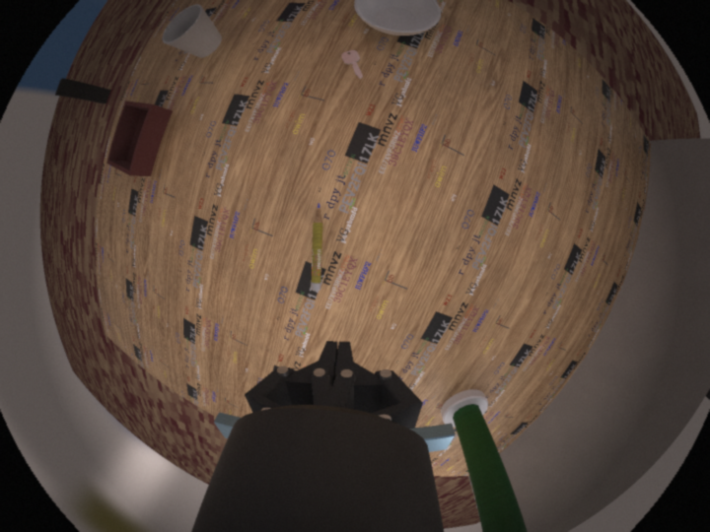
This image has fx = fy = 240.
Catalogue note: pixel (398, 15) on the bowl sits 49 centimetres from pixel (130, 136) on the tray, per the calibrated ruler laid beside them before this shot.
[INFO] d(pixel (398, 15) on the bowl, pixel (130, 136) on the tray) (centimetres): 49
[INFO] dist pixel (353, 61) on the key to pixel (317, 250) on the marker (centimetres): 25.4
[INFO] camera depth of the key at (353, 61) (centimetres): 22.6
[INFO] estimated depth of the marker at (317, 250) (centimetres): 28.5
